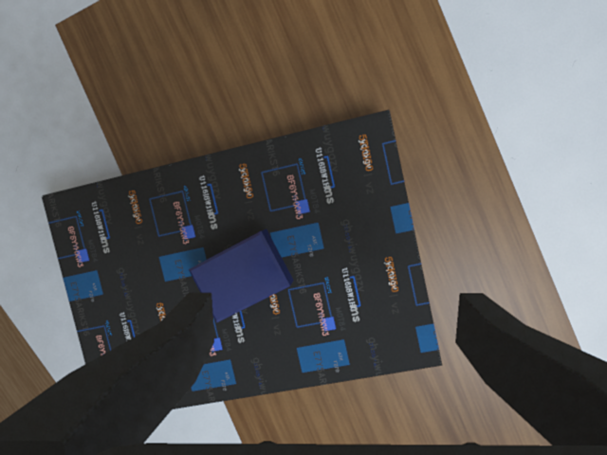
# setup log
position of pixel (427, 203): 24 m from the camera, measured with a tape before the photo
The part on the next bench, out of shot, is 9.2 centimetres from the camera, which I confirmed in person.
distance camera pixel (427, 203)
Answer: I think there's been a mix-up: it looks like 23.6 centimetres, not 24 m.
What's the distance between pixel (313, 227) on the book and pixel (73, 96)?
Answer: My estimate is 18 centimetres.
